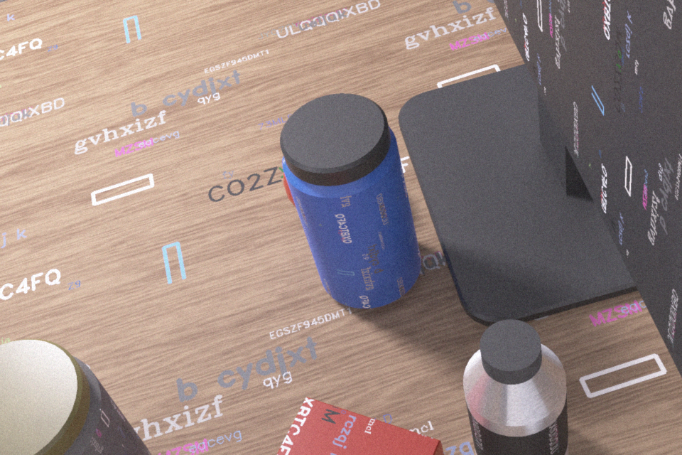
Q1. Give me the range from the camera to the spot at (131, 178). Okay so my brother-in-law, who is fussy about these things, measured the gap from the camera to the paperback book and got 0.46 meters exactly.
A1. Its depth is about 0.787 meters.

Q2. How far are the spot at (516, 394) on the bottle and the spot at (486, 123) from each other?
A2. roughly 0.285 meters

